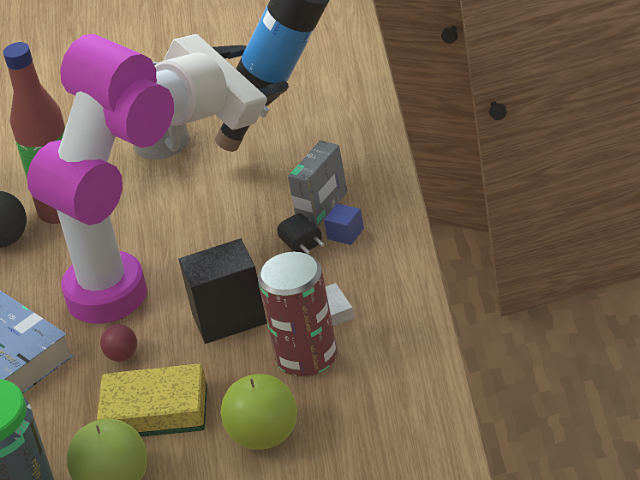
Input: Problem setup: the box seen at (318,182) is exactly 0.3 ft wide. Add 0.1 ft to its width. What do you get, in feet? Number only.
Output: 0.4
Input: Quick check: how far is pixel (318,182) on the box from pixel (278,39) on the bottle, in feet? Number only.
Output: 0.6
